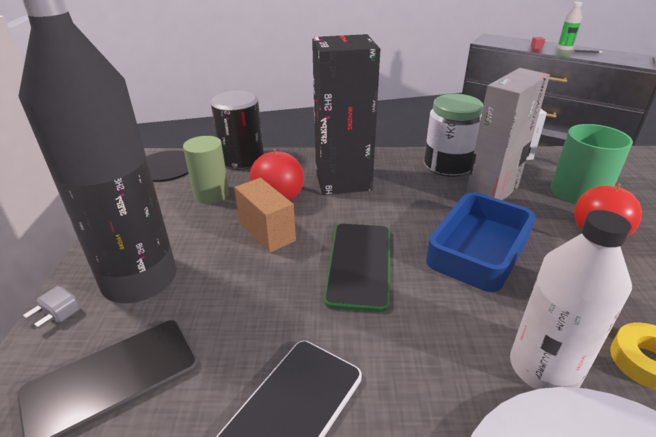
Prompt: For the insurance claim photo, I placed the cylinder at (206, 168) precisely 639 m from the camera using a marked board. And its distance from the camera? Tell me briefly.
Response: 639 m can't be right. It looks like about 639 millimeters.

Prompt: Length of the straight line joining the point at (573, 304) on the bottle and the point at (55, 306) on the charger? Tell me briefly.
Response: They're about 494 millimeters apart.

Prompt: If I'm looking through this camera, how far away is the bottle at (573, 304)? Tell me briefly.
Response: Approximately 354 millimeters.

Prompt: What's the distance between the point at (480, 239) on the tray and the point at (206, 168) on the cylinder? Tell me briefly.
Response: Around 385 millimeters.

